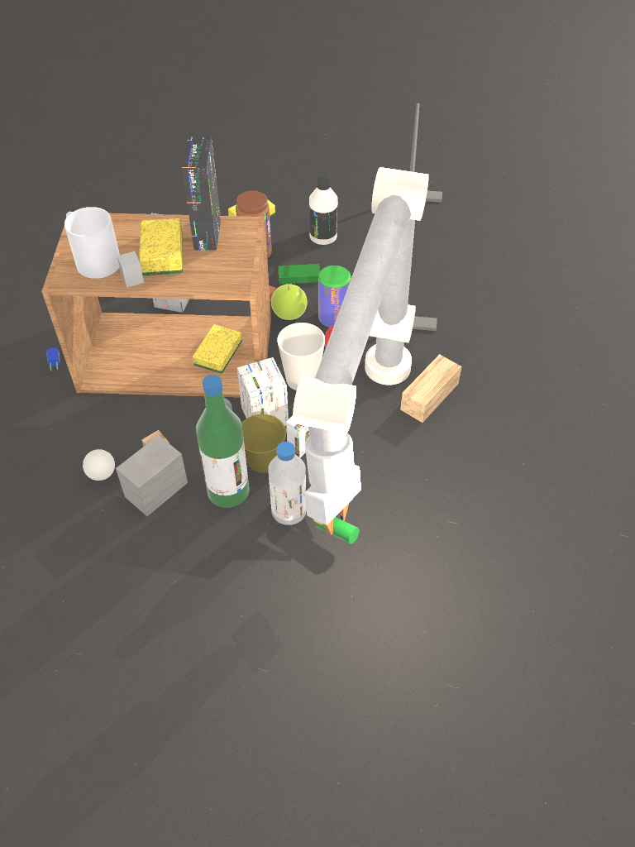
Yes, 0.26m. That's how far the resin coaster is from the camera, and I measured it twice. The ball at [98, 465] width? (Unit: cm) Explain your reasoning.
Depth ~ 153.6 cm
Endpoints: (87, 475), (109, 454)
Size in pixels = sqrt((109 - 87)**2 + (475 - 454)**2) = 30 px
Focal length ~ 850 px
True size = depth * size in pixels / focal length = 153.6 * 30 / 850 = 5.4 cm
